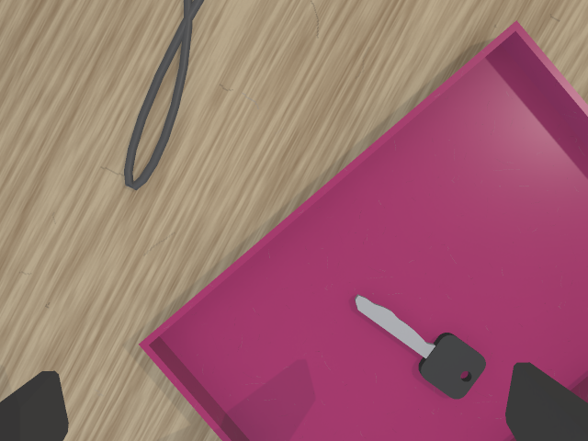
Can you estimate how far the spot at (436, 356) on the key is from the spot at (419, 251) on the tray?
3.8 cm
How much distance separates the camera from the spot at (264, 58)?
16.2 cm
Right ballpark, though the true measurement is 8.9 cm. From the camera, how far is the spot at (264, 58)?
8.9 cm
